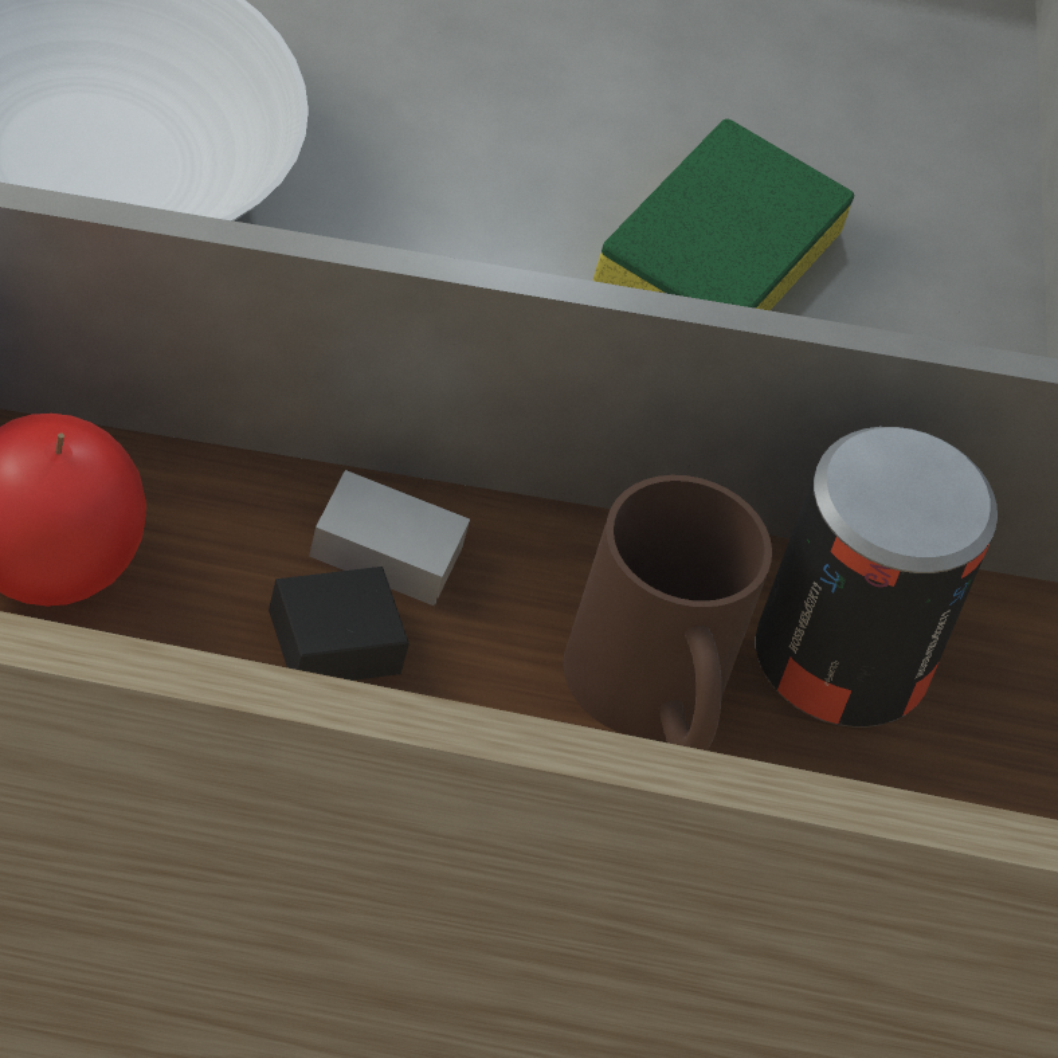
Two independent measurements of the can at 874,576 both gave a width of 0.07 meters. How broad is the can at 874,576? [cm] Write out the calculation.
True size = 7.0 cm (as stated)
No estimate is needed, so the answer is 7.0 cm.
